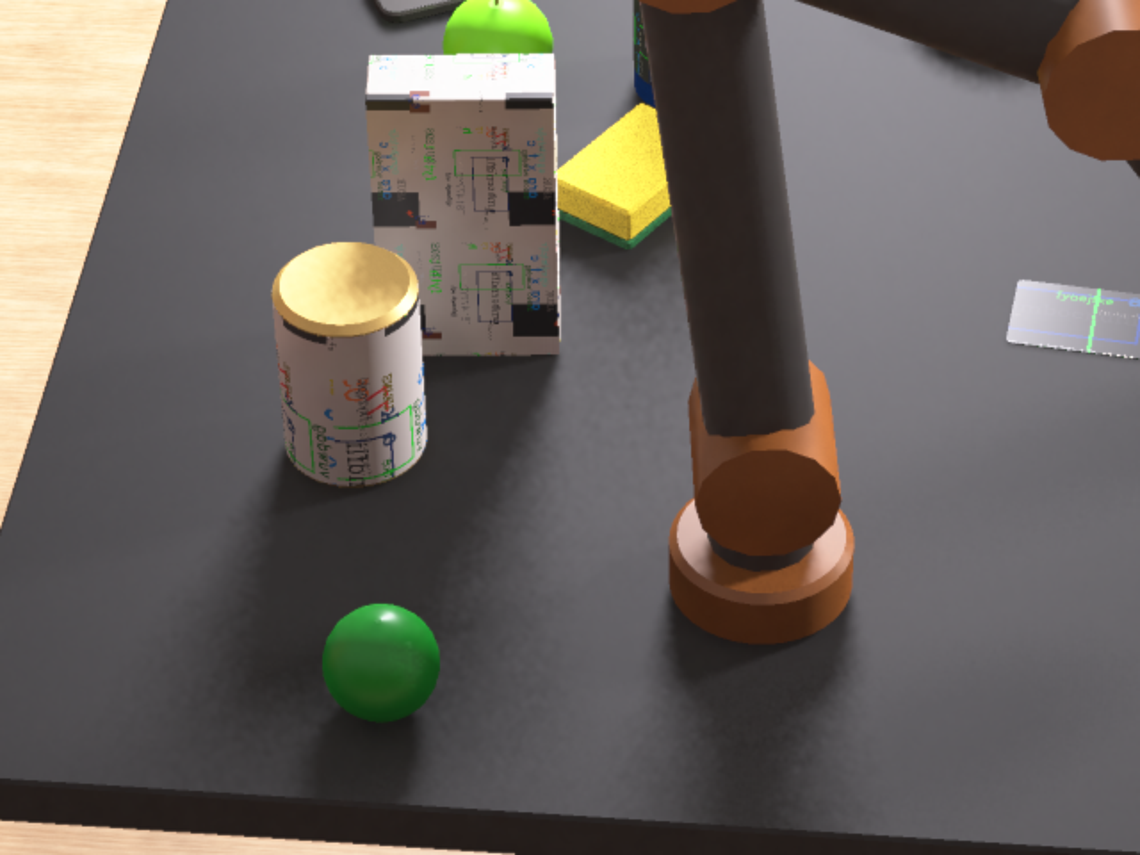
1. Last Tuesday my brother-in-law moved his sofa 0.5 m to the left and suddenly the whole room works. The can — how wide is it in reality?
0.07 m
